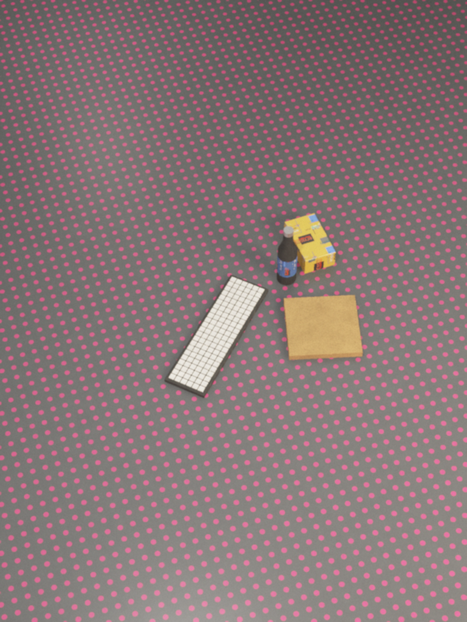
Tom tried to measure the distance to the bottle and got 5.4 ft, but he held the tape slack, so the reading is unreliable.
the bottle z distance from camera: 12.8 ft
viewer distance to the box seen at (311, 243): 13.2 ft
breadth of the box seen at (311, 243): 0.3 ft
